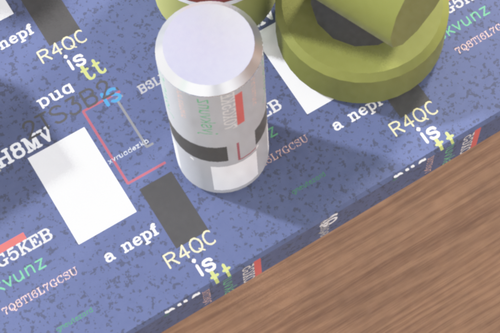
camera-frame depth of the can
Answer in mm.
665
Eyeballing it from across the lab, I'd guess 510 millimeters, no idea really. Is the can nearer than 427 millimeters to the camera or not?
No
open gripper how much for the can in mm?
51
